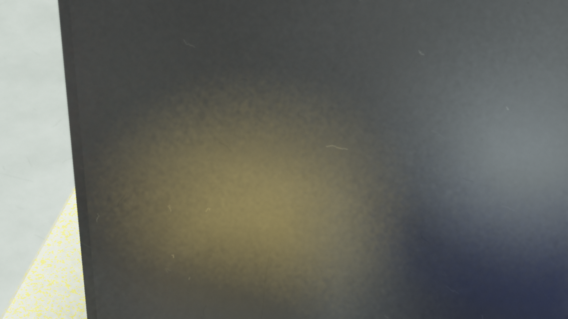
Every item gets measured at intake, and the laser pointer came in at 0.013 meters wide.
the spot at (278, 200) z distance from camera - 0.516 meters
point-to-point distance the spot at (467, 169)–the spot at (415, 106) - 0.019 meters
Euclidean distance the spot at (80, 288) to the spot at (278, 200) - 0.34 meters
